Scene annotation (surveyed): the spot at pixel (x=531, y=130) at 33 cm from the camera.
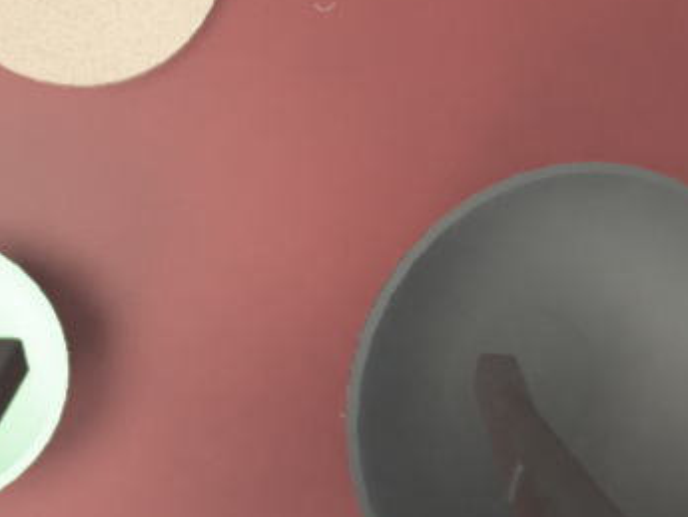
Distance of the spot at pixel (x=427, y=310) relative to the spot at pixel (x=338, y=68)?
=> Approximately 12.3 cm.
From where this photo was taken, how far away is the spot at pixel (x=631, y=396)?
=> Approximately 33.6 cm.
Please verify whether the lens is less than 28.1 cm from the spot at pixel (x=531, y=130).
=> No.
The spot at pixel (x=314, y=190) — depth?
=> Approximately 30.7 cm.
